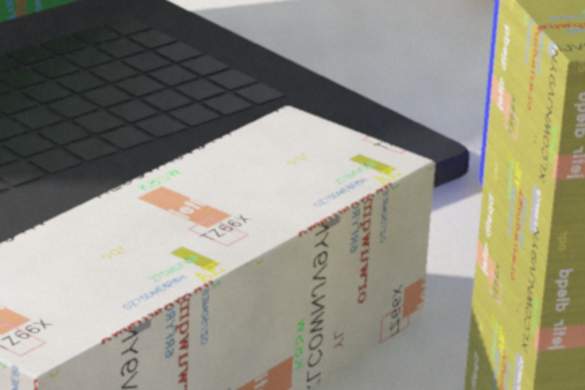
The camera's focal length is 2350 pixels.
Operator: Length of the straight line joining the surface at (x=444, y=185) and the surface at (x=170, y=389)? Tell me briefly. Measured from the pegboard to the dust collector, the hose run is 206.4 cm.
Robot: The distance is about 25.6 cm.
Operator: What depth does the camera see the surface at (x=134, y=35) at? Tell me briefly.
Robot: Maybe 110.2 cm.
